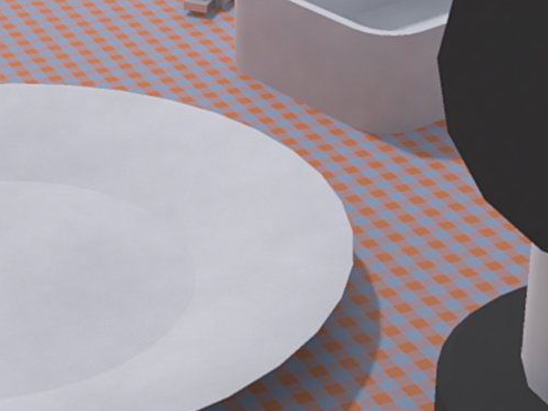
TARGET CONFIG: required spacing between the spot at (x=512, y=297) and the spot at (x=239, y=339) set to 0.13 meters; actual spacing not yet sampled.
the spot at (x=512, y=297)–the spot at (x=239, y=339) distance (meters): 0.087
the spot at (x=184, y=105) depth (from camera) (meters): 0.673
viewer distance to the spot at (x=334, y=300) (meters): 0.545
